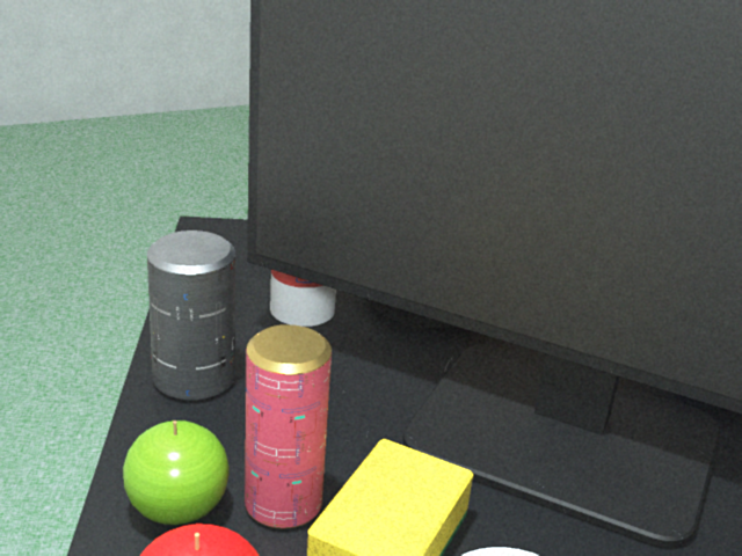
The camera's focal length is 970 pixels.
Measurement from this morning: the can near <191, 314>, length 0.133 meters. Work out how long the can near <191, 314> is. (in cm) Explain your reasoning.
Real size = 13.3 cm (from the question)
Answer: 13.3 cm
